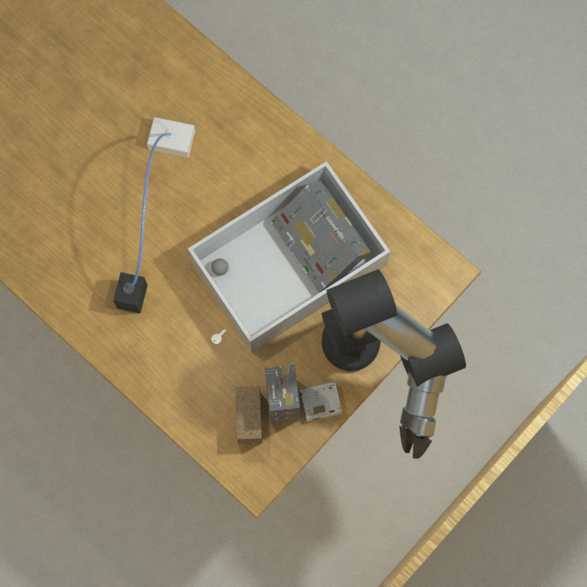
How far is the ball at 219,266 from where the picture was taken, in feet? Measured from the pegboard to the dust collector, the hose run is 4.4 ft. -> around 10.8 ft
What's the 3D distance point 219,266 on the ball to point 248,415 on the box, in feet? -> around 1.2 ft
